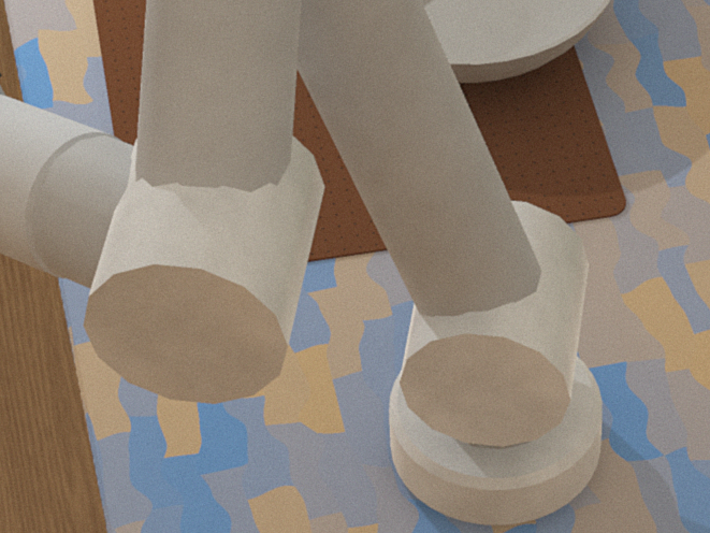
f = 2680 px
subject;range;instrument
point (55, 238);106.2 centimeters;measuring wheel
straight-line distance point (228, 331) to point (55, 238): 9.4 centimeters
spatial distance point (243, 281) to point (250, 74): 8.3 centimeters
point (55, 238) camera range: 106.2 centimeters
